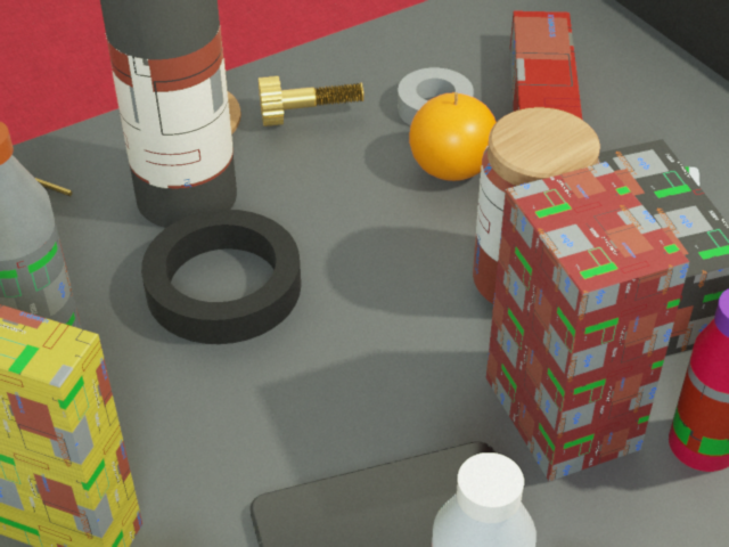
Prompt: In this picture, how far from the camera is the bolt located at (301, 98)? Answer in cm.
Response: Approximately 96.8 cm

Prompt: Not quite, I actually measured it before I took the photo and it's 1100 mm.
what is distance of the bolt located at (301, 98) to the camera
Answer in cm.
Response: 110 cm

